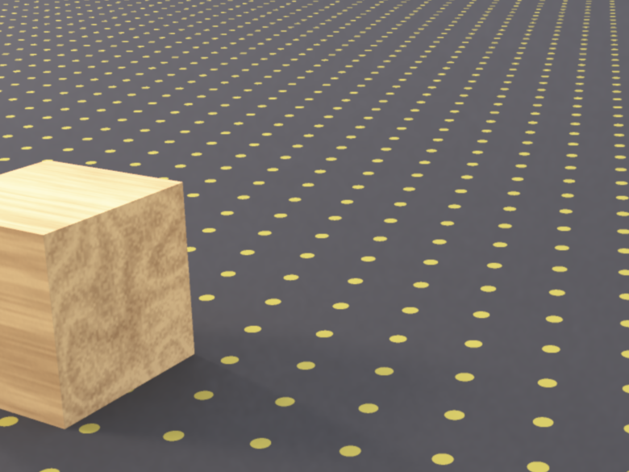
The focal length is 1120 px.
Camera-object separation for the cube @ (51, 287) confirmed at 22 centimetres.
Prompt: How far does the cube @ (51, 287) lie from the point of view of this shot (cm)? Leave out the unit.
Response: 22

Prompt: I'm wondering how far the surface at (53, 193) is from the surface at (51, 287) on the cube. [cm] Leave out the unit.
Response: 3

